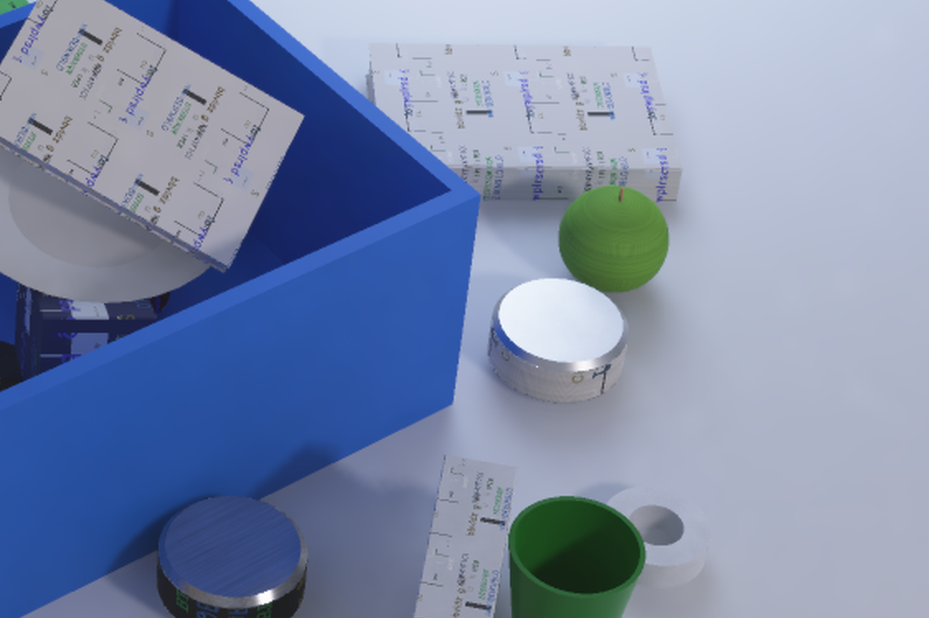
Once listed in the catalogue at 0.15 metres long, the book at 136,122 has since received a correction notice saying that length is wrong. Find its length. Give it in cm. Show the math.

Distance ≈ 154.2 cm
Edges: (10, 49), (265, 195)
Size in pixels = sqrt((265 - 10)^2 + (195 - 49)^2) = 294 px
Focal length ≈ 2600 px
Physical size = distance * size in pixels / focal length = 154.2 * 294 / 2600 = 17.4 cm
